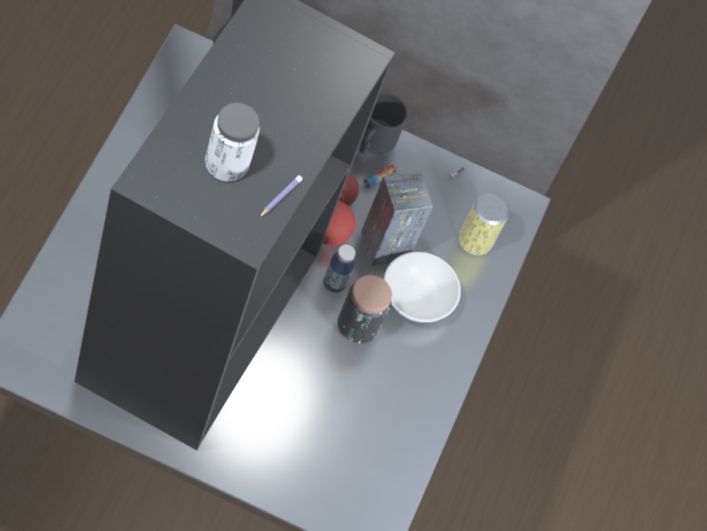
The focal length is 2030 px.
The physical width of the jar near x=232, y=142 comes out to 0.06 m.
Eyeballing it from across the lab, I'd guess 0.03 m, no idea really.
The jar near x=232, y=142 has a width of 0.06 m.
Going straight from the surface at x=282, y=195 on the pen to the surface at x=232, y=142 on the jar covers 0.13 m.
